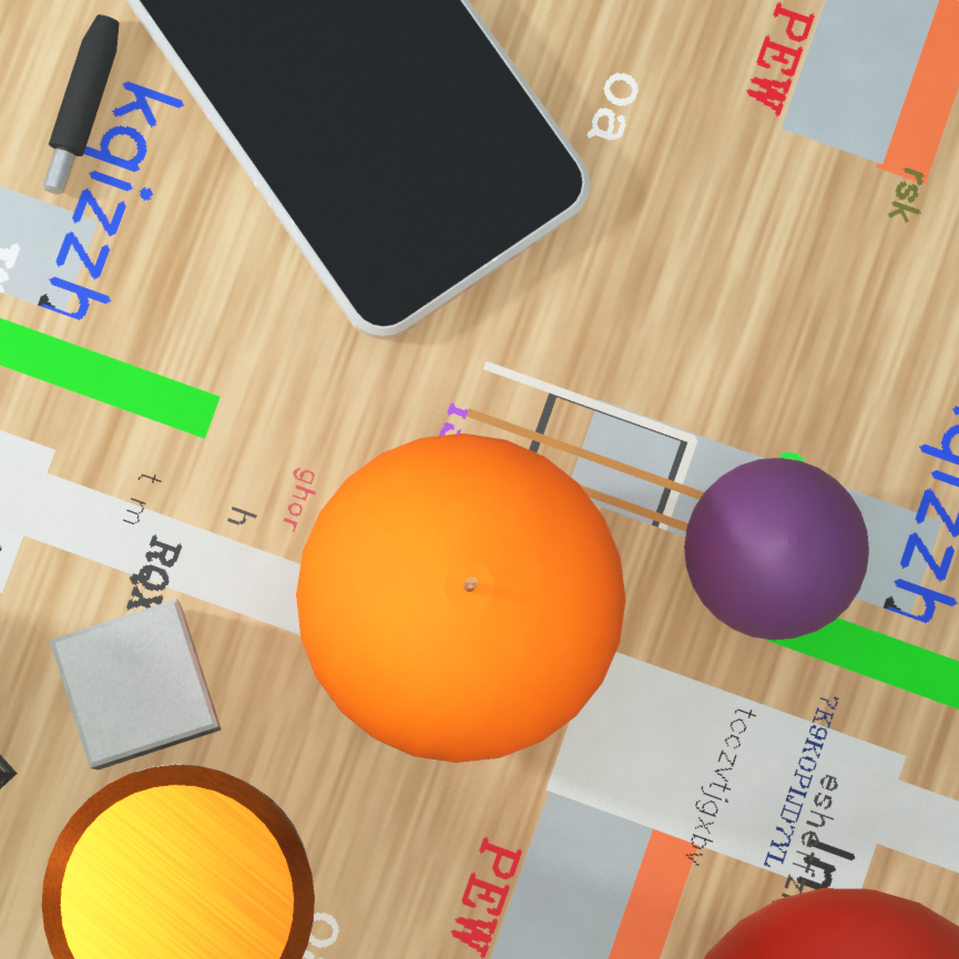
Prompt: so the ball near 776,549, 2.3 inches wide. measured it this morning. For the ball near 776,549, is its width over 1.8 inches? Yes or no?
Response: yes

